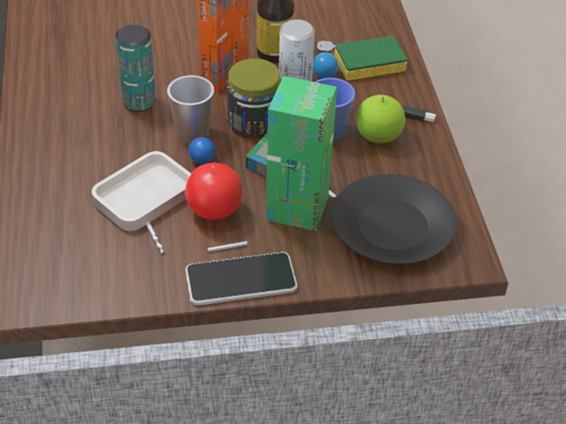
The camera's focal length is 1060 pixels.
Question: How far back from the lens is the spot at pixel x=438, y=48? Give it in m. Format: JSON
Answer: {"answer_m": 3.28}

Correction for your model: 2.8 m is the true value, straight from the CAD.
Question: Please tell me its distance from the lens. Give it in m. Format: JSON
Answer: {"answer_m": 2.8}

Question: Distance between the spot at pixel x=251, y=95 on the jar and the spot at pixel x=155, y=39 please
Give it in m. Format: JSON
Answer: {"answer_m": 0.267}

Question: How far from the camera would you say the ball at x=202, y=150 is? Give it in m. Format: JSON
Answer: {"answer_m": 1.334}

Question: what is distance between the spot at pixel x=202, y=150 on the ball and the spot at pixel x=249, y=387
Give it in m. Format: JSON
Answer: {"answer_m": 0.467}

